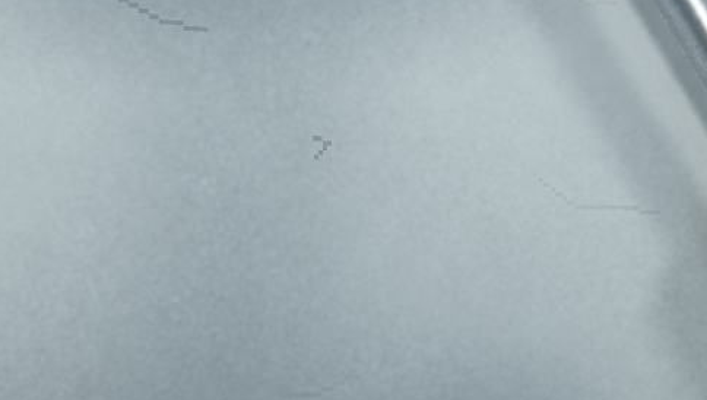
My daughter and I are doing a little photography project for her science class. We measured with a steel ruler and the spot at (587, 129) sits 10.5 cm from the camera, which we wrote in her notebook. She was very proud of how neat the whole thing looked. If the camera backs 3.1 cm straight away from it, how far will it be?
13.6 cm
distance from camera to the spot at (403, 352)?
9.1 cm
